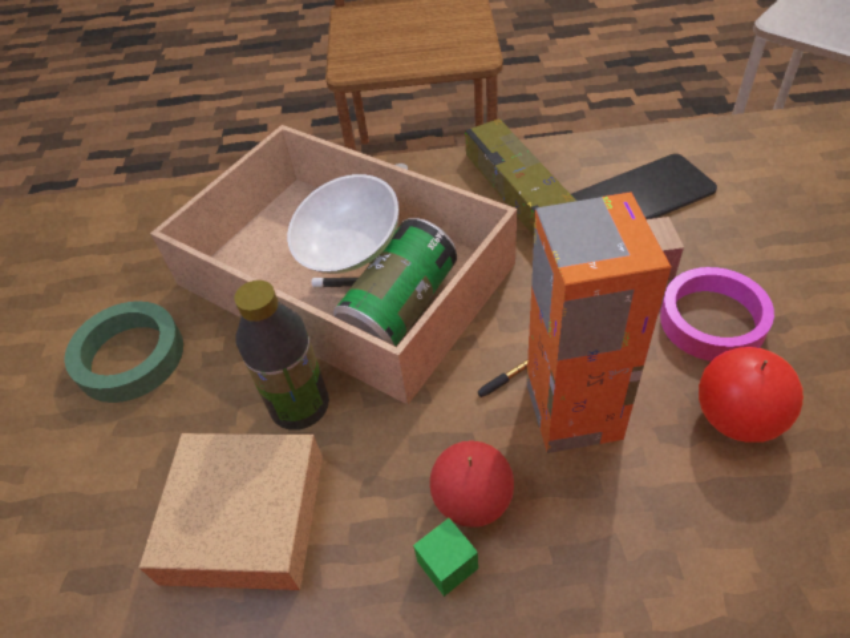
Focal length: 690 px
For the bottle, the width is 52 mm.
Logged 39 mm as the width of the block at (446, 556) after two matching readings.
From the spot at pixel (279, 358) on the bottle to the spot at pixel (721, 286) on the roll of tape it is 460 mm.
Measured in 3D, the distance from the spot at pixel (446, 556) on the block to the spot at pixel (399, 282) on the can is 263 mm.
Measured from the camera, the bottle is 584 mm away.
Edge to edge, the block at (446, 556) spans 39 mm.
